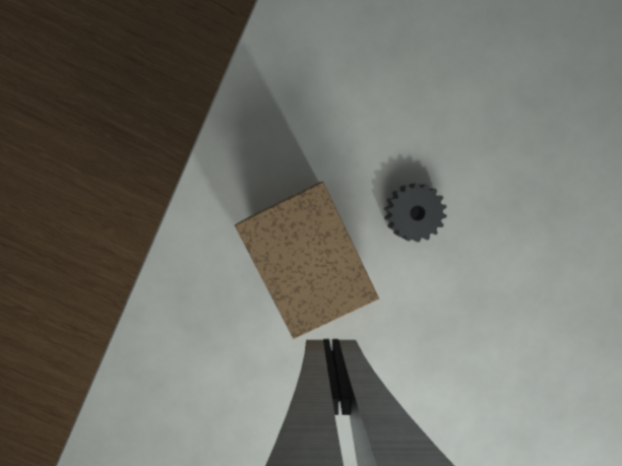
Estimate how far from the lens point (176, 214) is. 31.5 centimeters.
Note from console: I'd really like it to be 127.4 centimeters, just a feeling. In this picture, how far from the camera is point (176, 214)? 31.5 centimeters.
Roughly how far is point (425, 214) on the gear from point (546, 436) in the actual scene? 24.3 centimeters.
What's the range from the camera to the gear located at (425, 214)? 30.2 centimeters.
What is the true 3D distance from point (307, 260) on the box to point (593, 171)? 25.8 centimeters.
